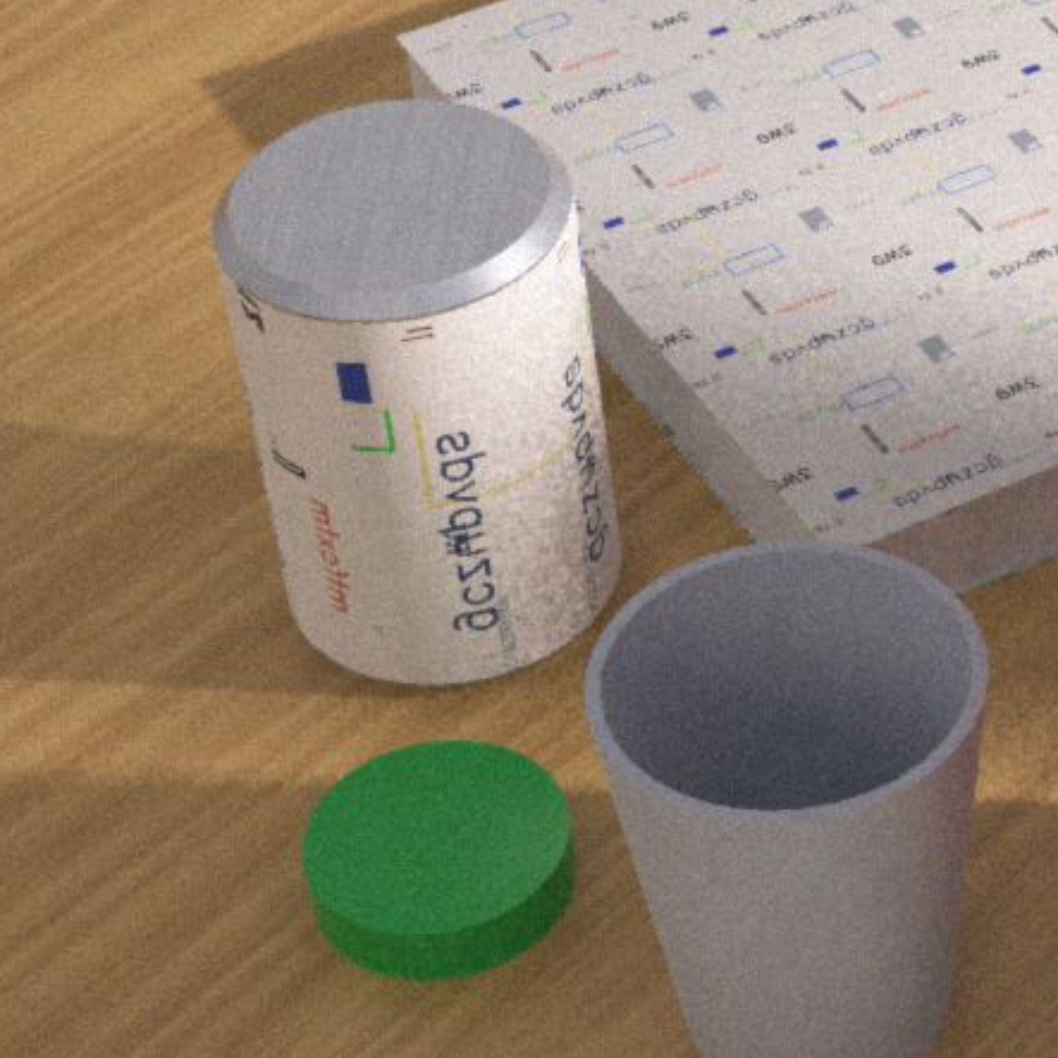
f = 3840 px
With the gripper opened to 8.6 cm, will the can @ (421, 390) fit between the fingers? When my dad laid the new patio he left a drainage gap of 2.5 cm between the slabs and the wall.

yes

